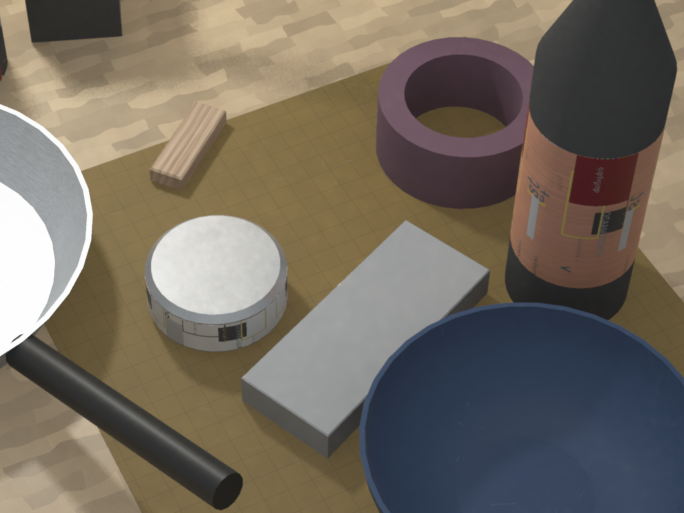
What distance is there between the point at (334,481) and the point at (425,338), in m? That's roughly 0.095 metres.
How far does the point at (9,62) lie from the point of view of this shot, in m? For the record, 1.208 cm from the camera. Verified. That 1.208 cm doesn't fit this picture. I'd estimate 1.208 metres.
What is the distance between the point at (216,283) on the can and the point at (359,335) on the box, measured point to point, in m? My estimate is 0.09 metres.
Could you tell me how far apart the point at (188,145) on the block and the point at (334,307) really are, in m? Roughly 0.171 metres.
